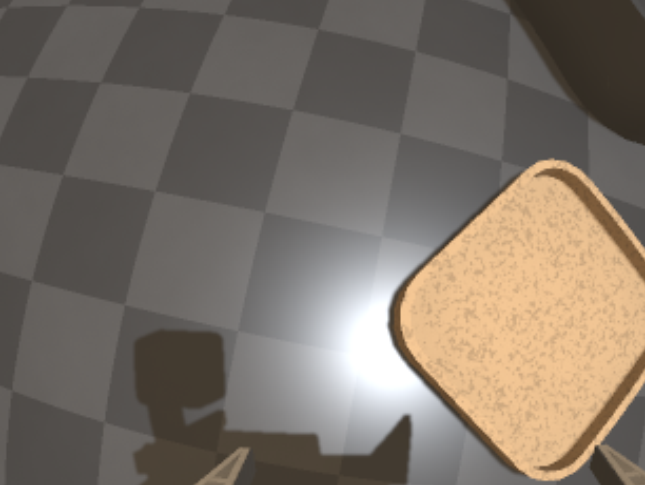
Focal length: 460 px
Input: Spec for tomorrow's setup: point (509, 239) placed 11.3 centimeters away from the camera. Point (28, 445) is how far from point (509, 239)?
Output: approximately 25.2 centimeters
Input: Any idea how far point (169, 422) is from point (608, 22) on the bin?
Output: approximately 28.5 centimeters
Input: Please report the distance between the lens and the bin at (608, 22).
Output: approximately 18.5 centimeters
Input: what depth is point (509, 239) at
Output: approximately 20.5 centimeters
